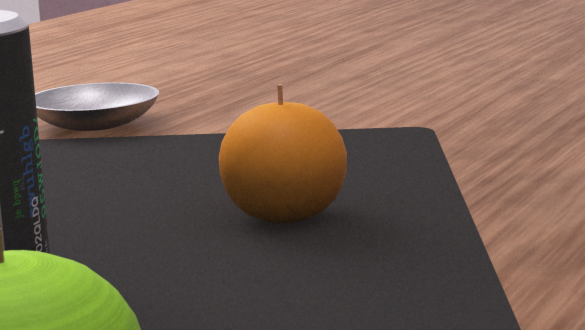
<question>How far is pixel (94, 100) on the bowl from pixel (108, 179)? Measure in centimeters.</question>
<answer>18.6 cm</answer>
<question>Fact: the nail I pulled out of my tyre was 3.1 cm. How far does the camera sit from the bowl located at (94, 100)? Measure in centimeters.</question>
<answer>91.1 cm</answer>
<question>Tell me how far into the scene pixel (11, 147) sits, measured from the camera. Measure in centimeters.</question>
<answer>53.2 cm</answer>
